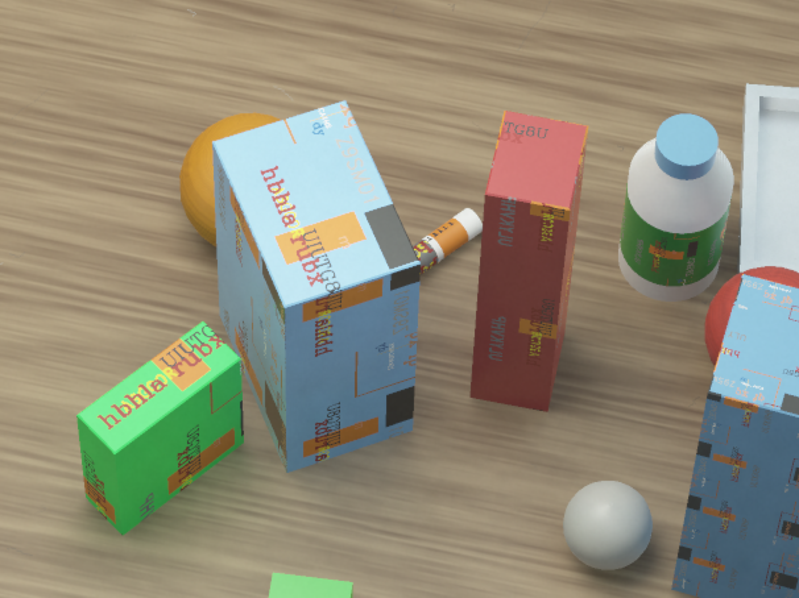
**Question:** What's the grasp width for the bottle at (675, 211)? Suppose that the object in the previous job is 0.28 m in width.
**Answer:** My estimate is 0.05 m.

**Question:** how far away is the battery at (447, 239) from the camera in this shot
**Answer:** Roughly 1.85 m from the viewpoint.

